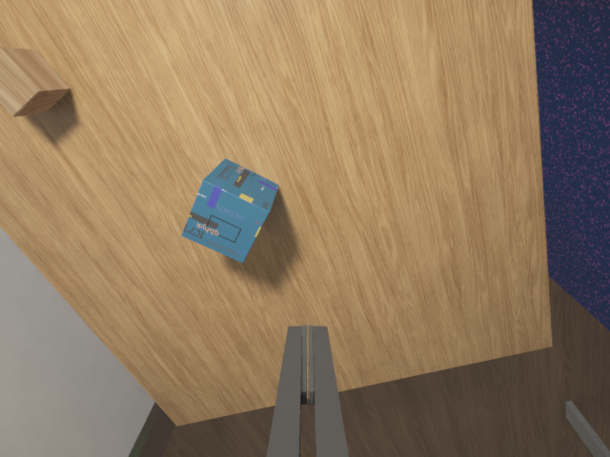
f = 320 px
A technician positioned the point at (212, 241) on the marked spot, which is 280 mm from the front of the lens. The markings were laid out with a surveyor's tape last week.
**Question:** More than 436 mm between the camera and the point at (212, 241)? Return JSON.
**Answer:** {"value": false}

